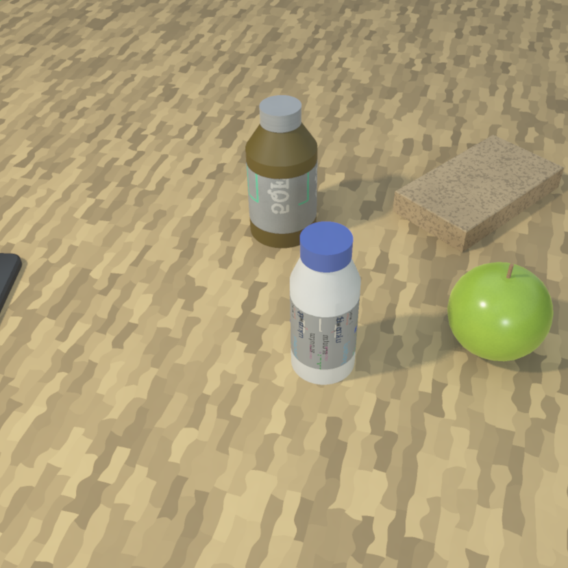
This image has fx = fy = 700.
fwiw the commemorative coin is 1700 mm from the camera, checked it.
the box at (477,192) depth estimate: 566 mm
